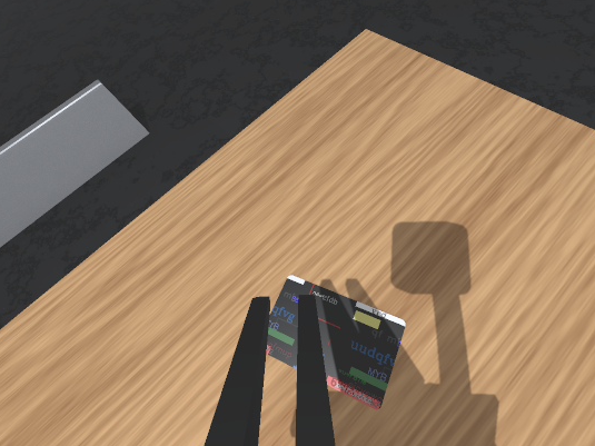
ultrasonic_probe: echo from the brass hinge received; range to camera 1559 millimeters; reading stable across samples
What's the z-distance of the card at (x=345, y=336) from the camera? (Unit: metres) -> 0.193 meters
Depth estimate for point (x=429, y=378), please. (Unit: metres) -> 0.173 meters
